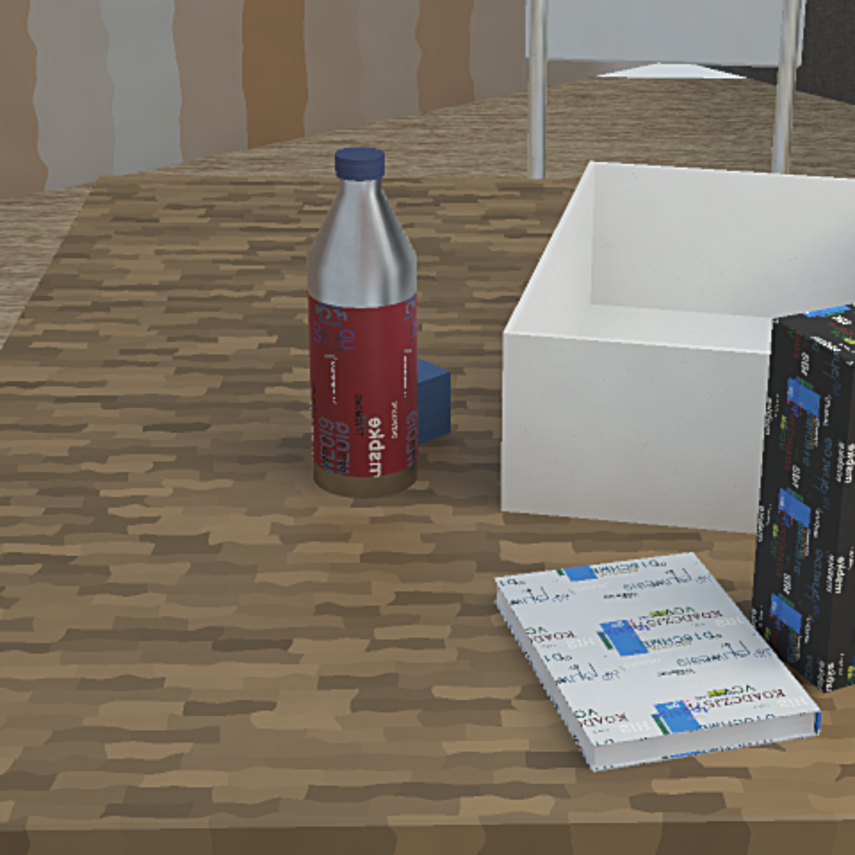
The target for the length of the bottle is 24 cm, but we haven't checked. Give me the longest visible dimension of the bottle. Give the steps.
Depth ≈ 119.9 cm
Opposite edges: (359, 146), (364, 497)
Size in pixels = √((364 − 359)² + (497 − 146)²) = 351 px
Focal length ≈ 1930 px
True size = depth × size in pixels ÷ focal length = 119.9 × 351 ÷ 1930 = 21.8 cm
